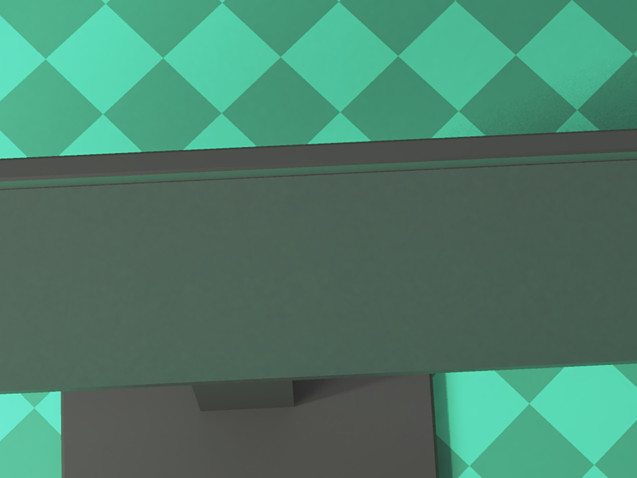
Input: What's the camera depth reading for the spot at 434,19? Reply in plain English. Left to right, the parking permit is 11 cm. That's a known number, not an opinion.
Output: Depth: 116.7 cm.
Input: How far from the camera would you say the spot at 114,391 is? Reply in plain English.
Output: I'd estimate 109.4 cm.
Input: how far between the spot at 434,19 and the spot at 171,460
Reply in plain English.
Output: About 32.2 cm, straight-line.
